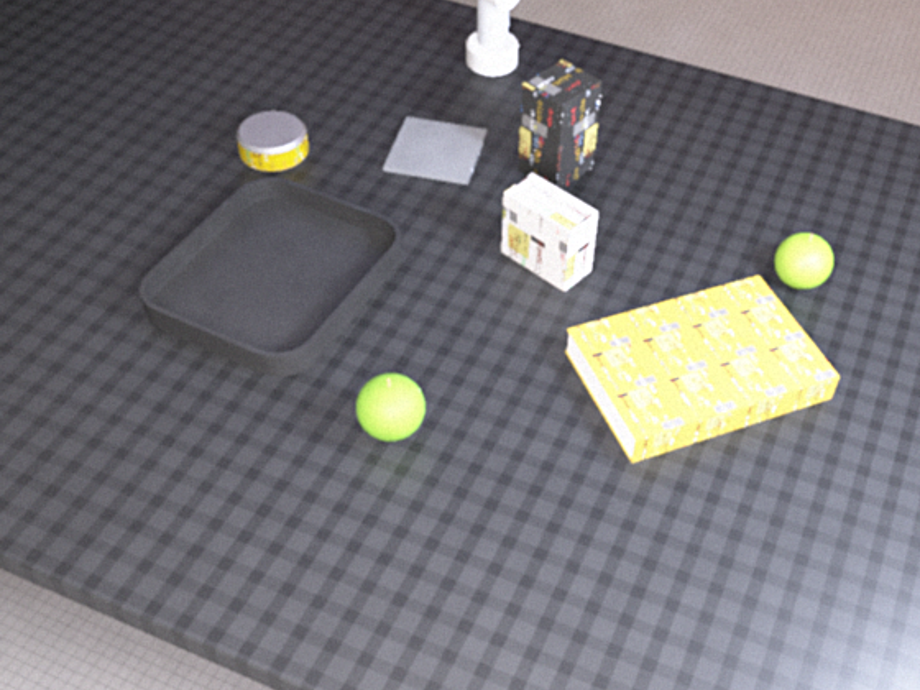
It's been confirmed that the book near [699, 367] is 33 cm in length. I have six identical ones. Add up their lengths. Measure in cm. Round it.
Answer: 198
